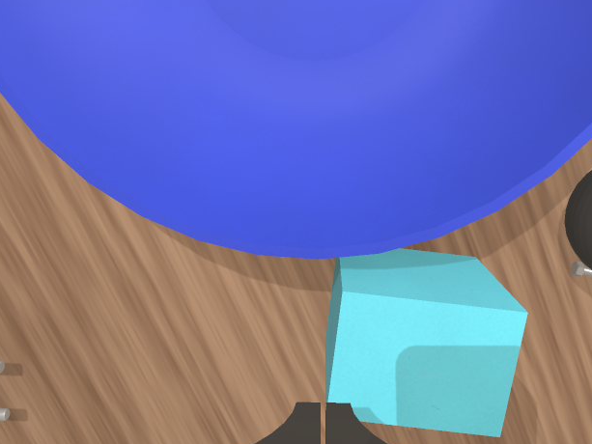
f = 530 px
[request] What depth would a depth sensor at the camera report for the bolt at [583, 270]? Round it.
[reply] 18cm.
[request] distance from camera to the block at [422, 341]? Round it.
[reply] 14cm.
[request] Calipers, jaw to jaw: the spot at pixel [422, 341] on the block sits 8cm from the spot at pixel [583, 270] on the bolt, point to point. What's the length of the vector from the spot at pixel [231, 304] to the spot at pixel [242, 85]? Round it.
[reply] 8cm.
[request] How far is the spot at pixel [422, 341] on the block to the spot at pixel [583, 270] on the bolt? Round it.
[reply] 8cm.
